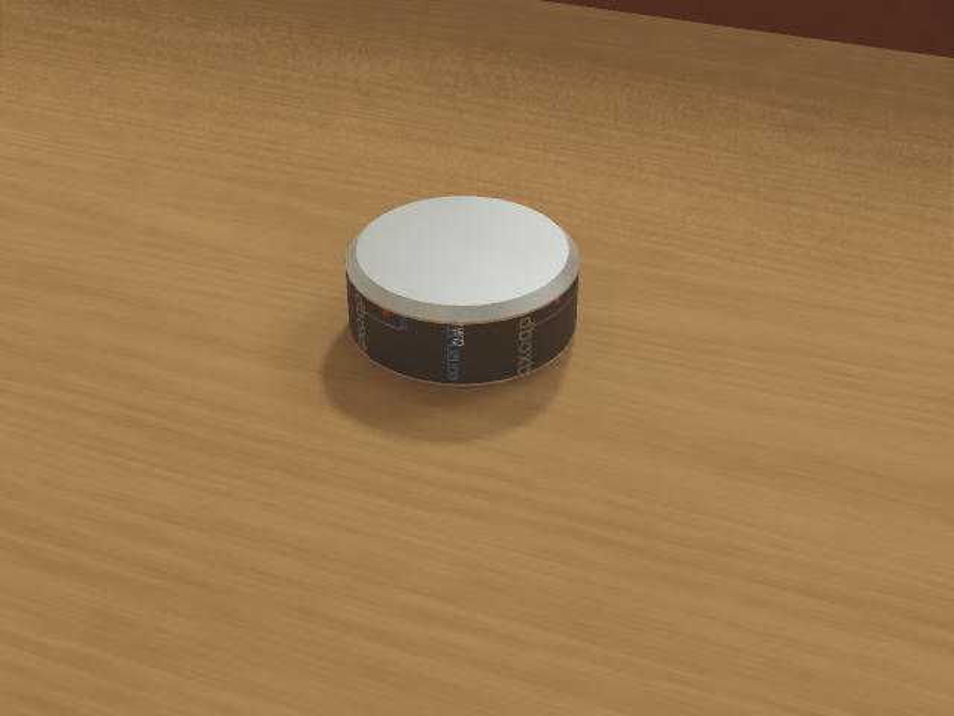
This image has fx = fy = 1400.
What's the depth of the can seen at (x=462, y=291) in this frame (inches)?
19
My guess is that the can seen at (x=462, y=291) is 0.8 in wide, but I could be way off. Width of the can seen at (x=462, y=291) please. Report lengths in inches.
3.2
